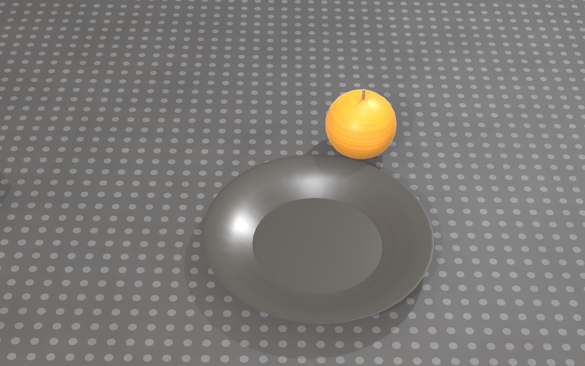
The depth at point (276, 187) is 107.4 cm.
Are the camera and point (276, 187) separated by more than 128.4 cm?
No
